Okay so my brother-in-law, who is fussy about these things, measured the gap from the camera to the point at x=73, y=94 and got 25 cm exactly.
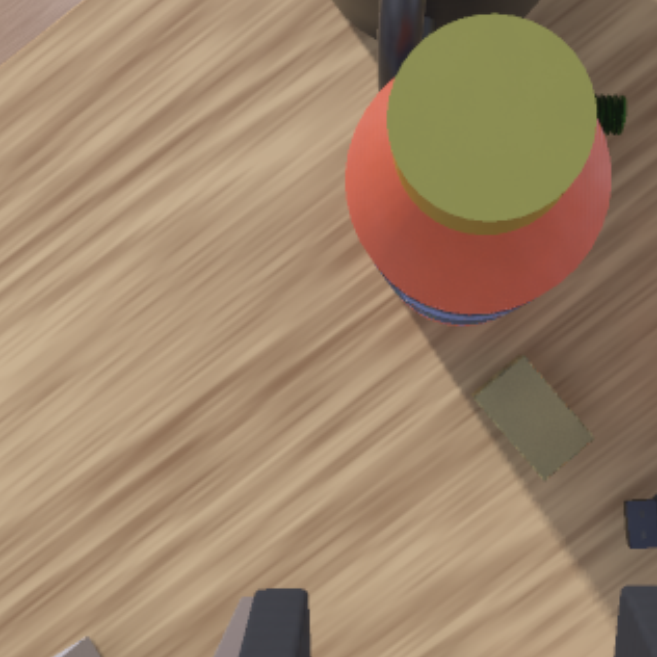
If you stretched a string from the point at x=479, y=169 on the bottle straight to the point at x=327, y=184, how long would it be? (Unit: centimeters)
~13.5 cm
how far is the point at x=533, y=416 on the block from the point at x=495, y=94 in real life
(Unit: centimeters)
~12.6 cm
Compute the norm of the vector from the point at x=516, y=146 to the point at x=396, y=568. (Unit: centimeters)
~15.9 cm
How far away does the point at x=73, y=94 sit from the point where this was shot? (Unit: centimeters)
25 cm
